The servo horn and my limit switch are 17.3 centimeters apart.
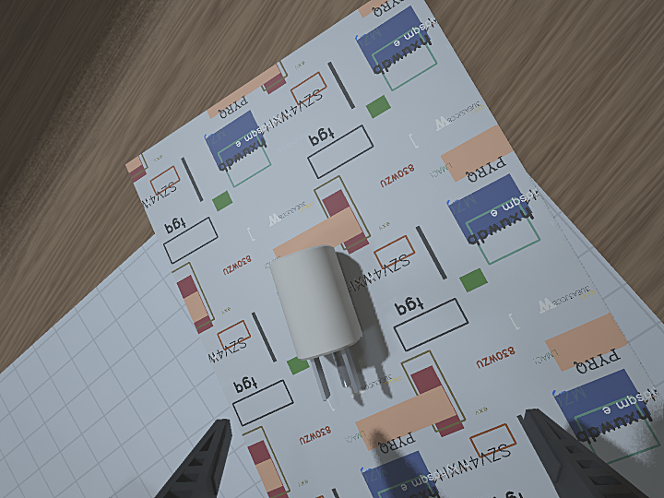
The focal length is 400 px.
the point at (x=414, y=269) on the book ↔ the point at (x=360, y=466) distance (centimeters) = 8.6
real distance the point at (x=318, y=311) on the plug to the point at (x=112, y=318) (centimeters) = 13.3
